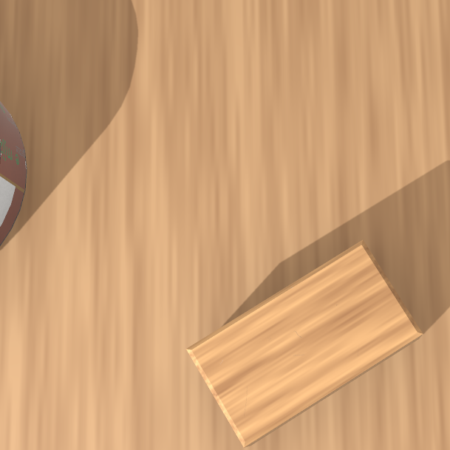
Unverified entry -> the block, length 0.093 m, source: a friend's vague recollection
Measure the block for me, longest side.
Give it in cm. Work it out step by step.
Distance from the camera ~ 31.2 cm
Opposite edges: (216, 398), (393, 287)
Size in the image = sqrt((393 - 216)**2 + (398 - 287)**2) = 209 px
Focal length ~ 960 px
Real size = distance from the camera * size in the image / focal length = 31.2 * 209 / 960 = 6.8 cm
